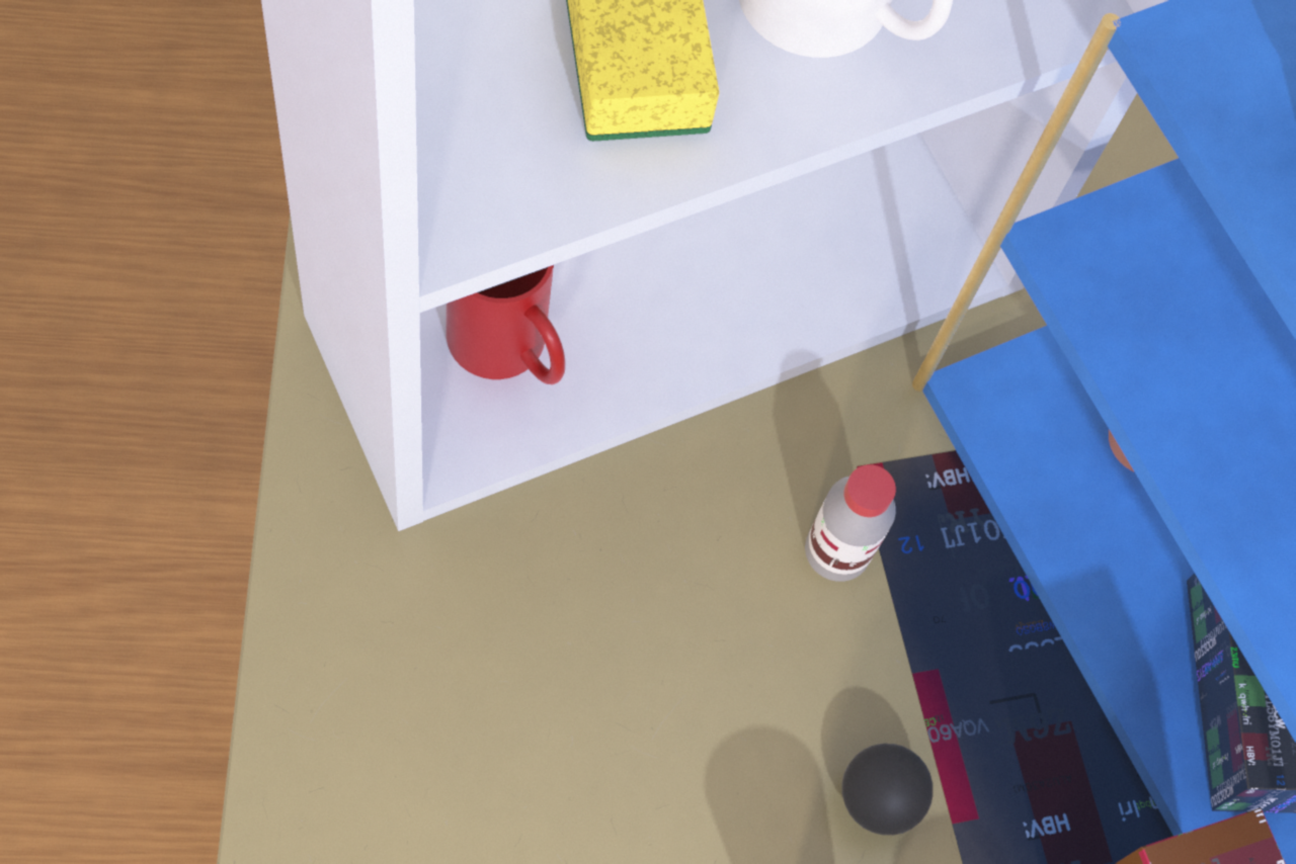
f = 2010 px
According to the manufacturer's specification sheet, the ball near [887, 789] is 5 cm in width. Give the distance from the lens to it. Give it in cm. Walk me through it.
Real span: about 5.0 cm, as given
Endpoints: (842, 789), (933, 789)
Span in the image = 933 - 842 = 91 px
Depth = focal length * real span / span in the image = 2010 * 5.0 / 91 = 110.4 cm
